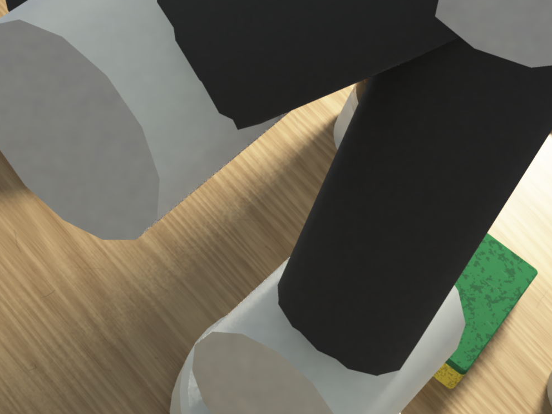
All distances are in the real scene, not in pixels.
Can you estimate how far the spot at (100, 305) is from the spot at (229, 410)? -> 14 cm
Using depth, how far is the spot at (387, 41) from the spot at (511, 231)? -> 49 cm
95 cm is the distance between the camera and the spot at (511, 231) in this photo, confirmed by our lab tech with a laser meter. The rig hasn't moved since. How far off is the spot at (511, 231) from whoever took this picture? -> 95 cm
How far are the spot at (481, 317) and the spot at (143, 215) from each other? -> 38 cm
